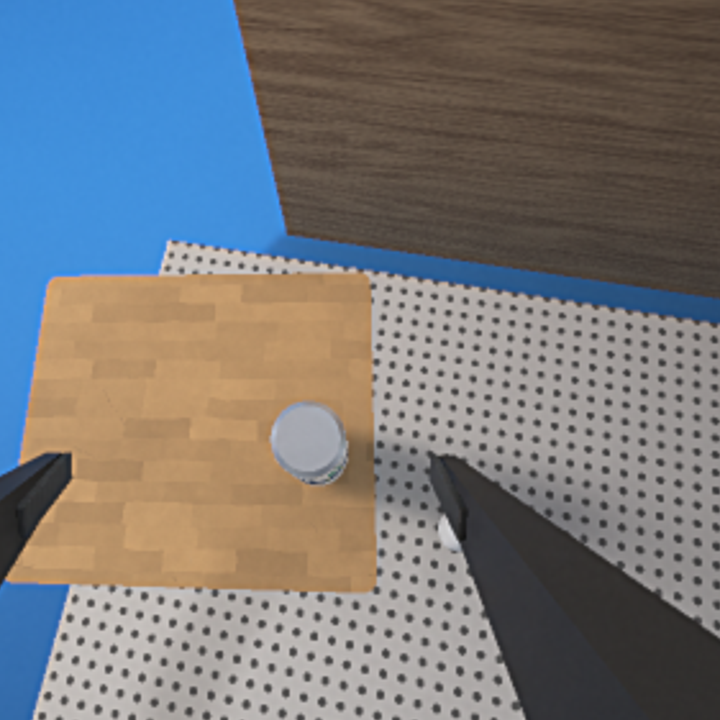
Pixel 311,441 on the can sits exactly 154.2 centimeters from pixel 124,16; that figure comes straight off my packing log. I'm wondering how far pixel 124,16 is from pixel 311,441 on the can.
154.2 centimeters
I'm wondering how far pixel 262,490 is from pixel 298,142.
63.9 centimeters
